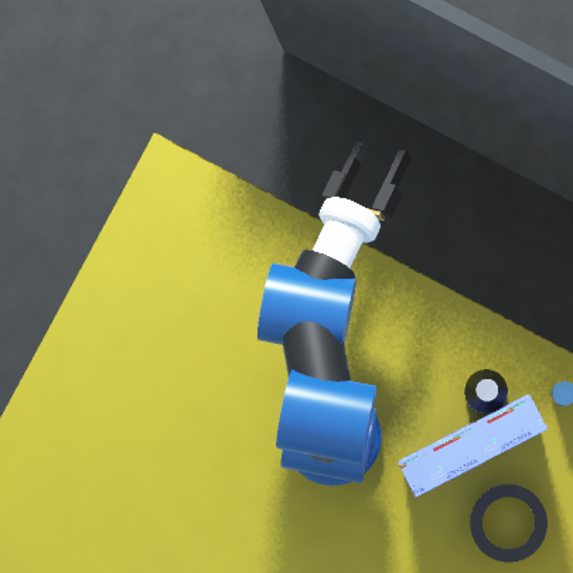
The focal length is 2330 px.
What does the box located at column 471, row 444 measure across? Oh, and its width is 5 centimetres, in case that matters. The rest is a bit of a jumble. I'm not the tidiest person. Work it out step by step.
True size: about 5.0 cm, as given
Answer: 5.0 cm
